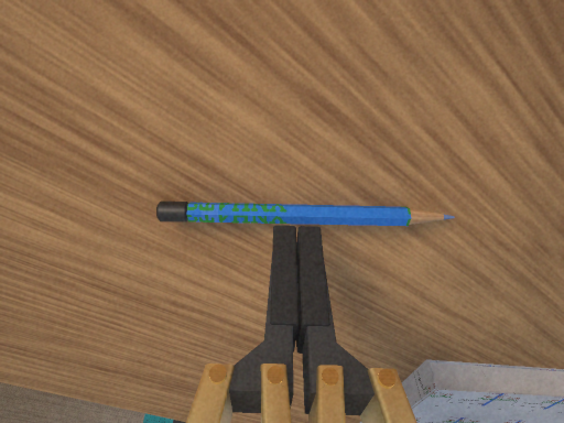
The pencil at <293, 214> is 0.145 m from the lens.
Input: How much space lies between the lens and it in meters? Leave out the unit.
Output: 0.145
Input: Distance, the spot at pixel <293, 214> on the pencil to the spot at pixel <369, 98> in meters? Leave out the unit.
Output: 0.054
